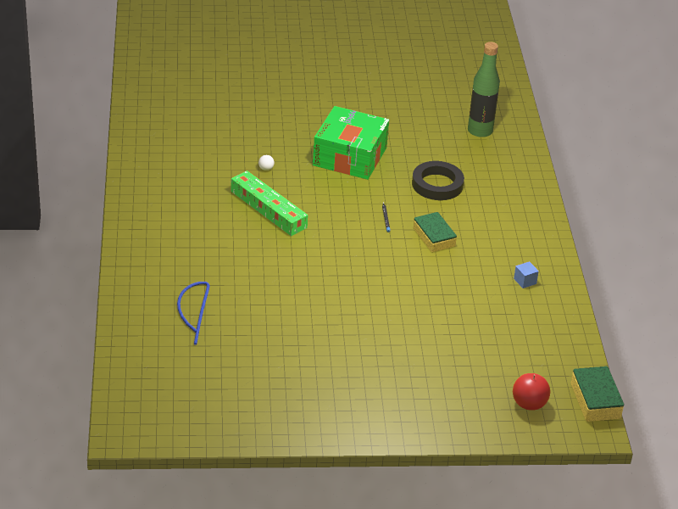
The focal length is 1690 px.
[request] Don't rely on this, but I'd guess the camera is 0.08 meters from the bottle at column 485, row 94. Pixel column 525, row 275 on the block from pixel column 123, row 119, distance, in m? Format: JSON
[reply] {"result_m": 1.04}
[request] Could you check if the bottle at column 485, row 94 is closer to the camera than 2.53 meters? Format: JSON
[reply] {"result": false}
